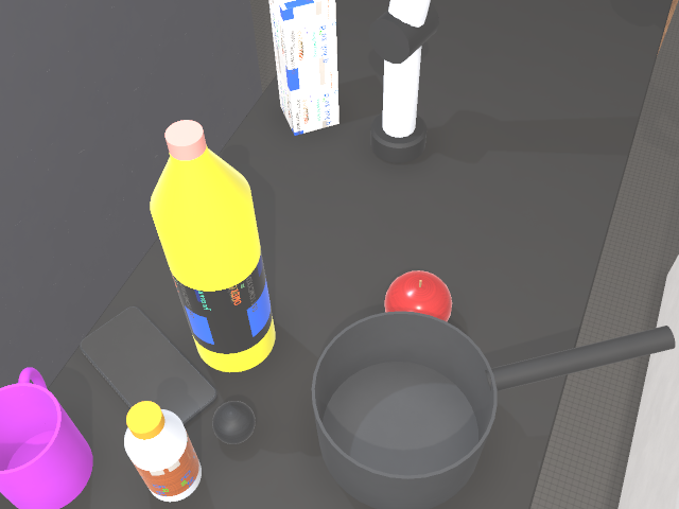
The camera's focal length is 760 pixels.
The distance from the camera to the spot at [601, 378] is 1589 millimetres.
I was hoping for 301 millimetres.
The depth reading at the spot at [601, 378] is 1589 millimetres.
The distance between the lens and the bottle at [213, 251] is 649 millimetres.
